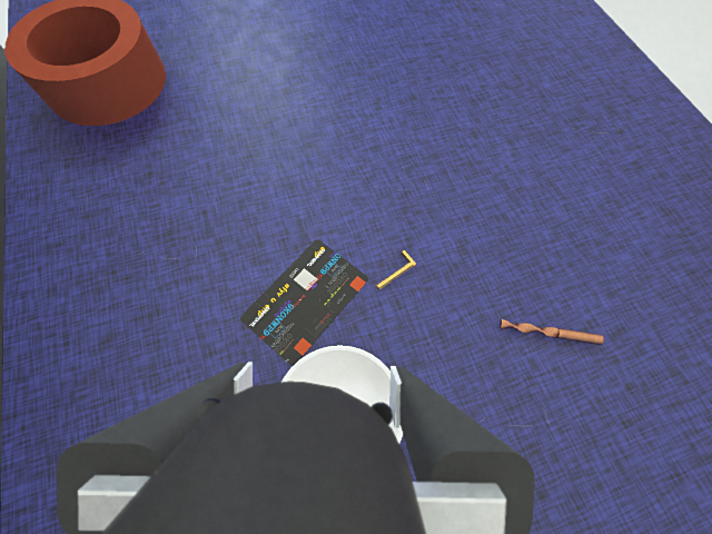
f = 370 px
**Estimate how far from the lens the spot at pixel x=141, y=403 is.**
Roughly 0.245 m from the viewpoint.

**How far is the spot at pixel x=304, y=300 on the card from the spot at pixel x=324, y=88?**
roughly 0.219 m

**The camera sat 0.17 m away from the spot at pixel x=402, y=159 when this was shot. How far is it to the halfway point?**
That comes to 0.085 m.

